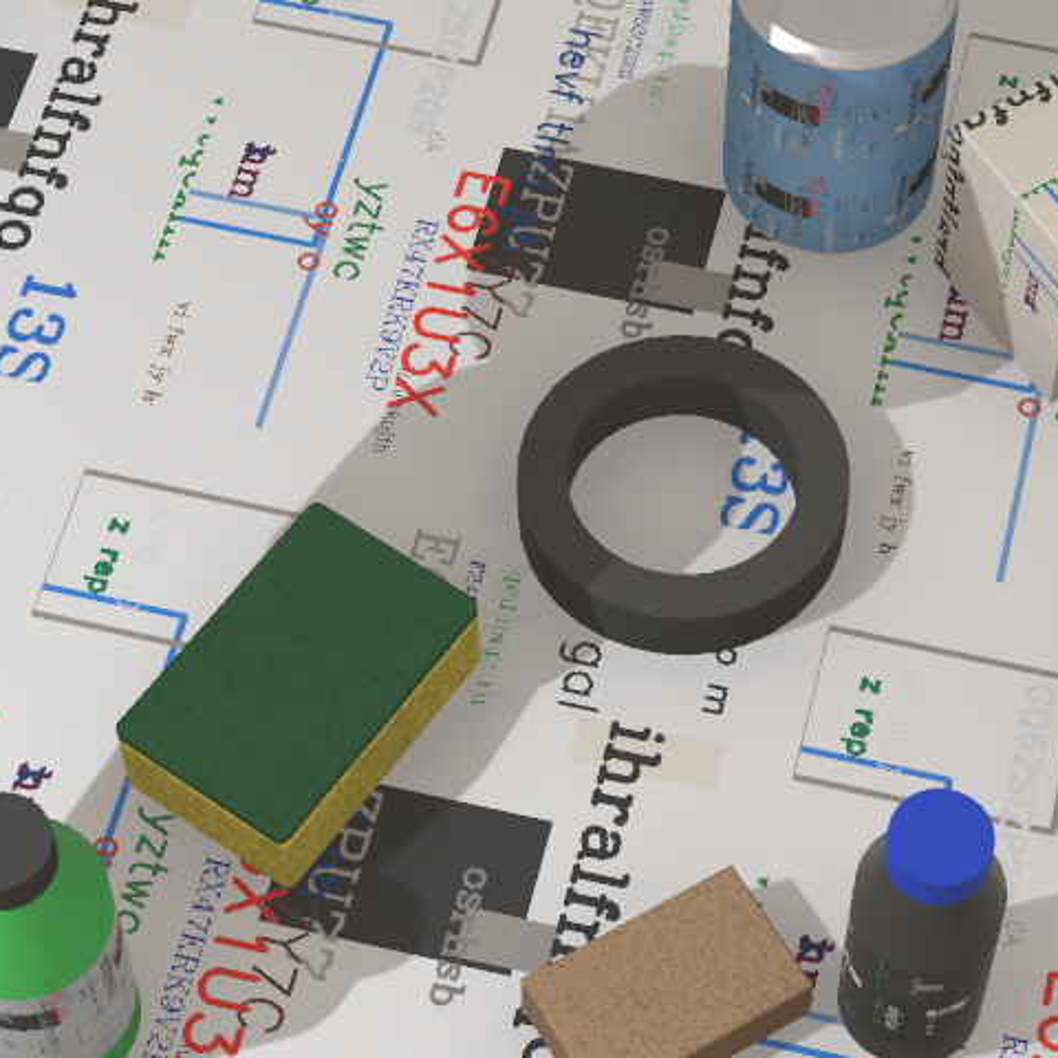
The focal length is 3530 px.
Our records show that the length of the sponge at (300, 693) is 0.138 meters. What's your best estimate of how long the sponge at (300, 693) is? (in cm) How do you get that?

Physical size: about 13.8 cm, as given
No estimate is needed, so the answer is 13.8 cm.
